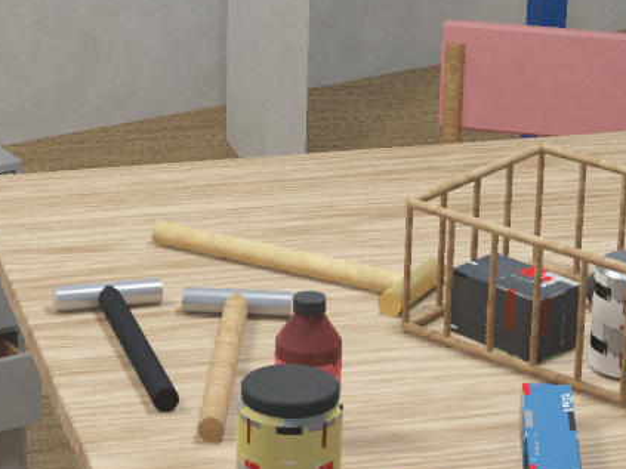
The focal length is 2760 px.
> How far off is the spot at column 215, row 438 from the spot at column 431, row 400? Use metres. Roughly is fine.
0.2 meters.
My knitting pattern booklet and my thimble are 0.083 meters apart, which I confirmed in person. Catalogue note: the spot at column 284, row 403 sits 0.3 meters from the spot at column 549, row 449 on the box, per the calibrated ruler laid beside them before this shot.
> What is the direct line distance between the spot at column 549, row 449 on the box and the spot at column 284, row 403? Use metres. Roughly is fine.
0.3 meters.
